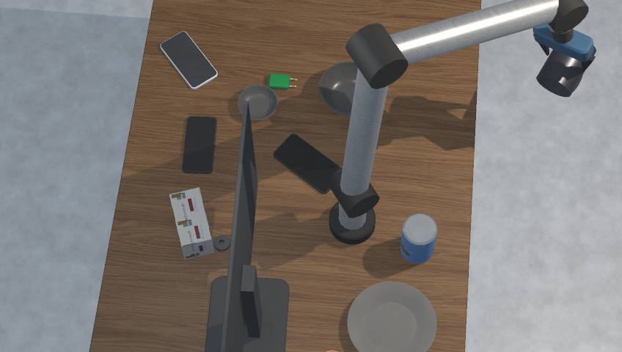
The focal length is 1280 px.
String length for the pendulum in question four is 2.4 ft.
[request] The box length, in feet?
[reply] around 0.5 ft
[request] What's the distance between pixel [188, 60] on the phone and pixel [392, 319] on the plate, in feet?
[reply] 2.6 ft
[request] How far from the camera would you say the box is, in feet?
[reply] About 9.1 ft from the camera.
